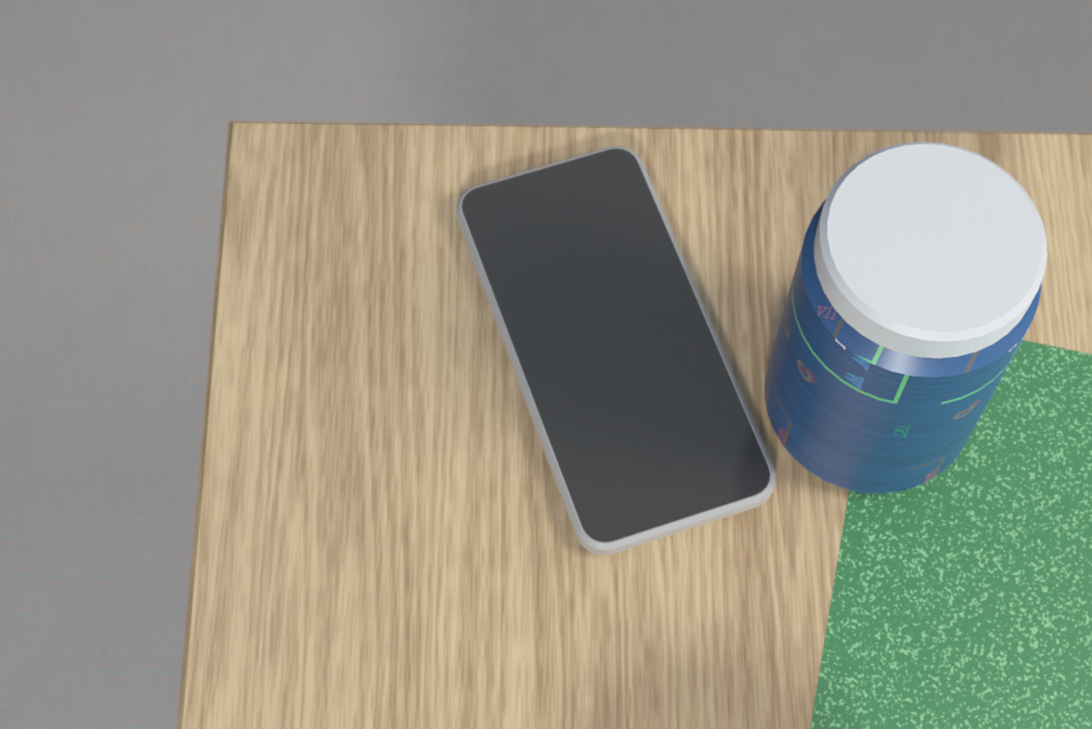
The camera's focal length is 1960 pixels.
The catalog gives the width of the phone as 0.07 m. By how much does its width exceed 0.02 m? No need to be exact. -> 0.05 m
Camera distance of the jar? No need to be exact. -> 0.55 m
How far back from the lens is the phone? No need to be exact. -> 0.67 m
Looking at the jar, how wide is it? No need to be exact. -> 0.07 m
